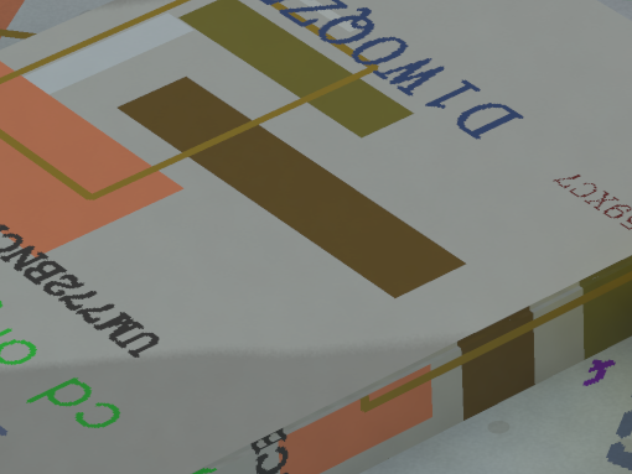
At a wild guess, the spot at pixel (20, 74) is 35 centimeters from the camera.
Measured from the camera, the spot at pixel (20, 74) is 97.7 centimeters away.
